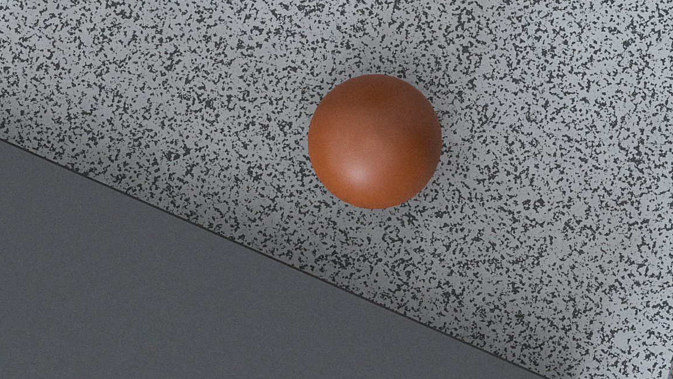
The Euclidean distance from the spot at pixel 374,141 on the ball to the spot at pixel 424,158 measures 2 centimeters.
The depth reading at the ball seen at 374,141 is 113 centimeters.
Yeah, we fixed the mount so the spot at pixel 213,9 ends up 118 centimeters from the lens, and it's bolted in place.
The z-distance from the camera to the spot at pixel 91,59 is 118 centimeters.
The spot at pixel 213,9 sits 118 centimeters from the camera.
